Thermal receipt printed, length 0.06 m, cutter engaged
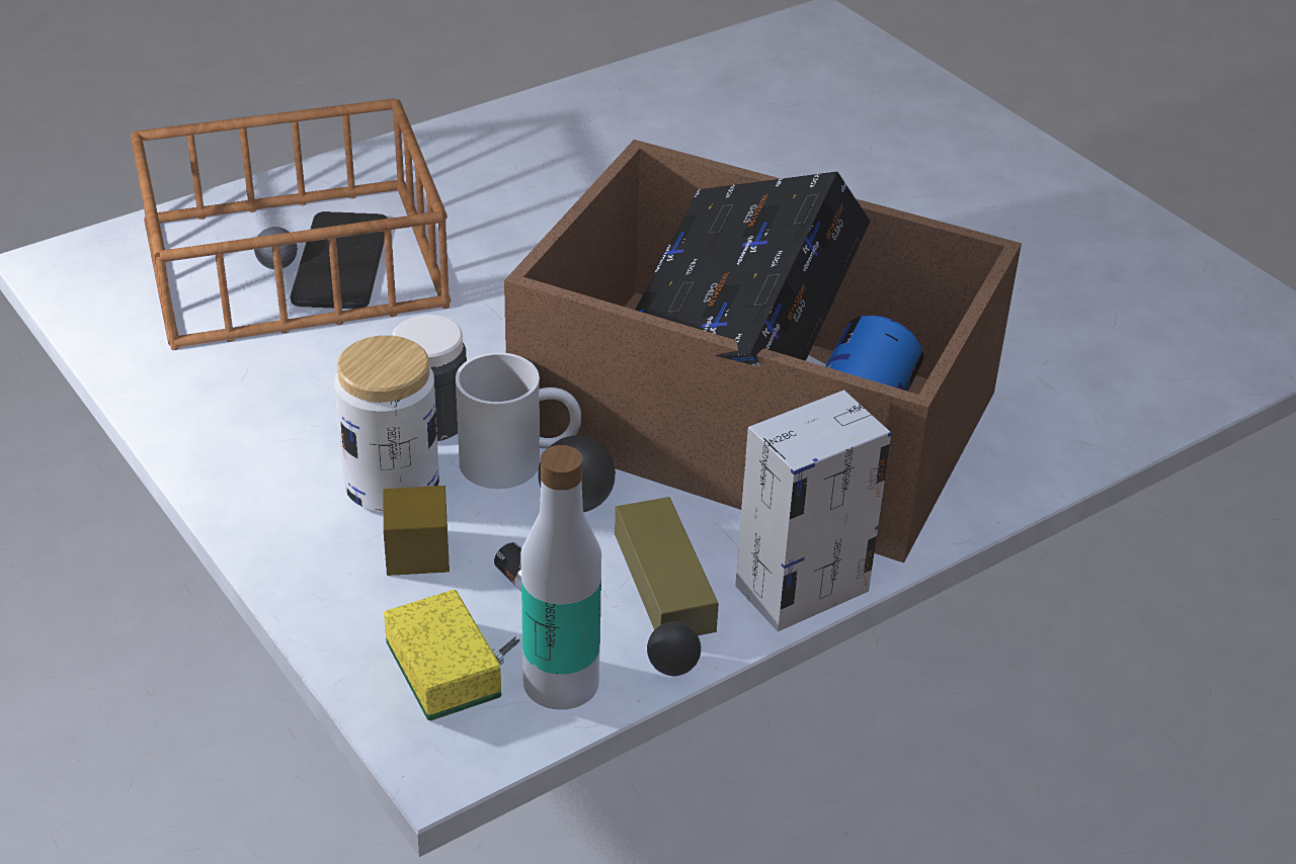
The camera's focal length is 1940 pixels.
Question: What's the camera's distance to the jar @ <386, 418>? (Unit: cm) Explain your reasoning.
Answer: Real span ≈ 12.9 cm
Edges: (380, 335), (393, 487)
Apparent span = √((393 − 380)² + (487 − 335)²) = 153 px
Distance = focal length × real span ÷ apparent span = 1940 × 12.9 ÷ 153 = 163.6 cm
